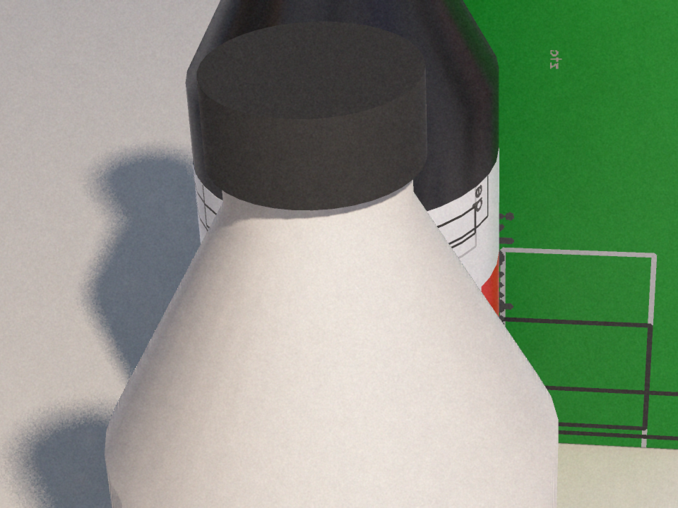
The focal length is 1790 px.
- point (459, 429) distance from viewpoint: 24 cm
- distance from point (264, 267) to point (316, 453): 2.5 cm
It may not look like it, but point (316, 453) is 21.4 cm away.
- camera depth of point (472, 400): 22.1 cm
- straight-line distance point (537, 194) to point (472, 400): 18.3 cm
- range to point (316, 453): 21.4 cm
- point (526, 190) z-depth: 39.9 cm
